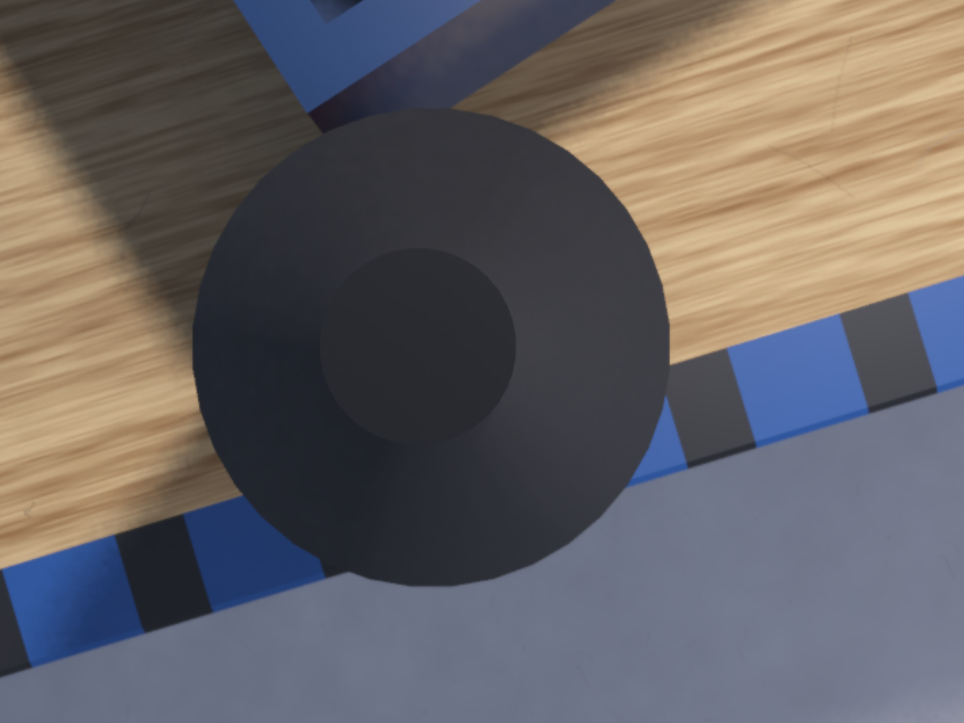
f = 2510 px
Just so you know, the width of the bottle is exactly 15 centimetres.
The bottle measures 15 centimetres across.
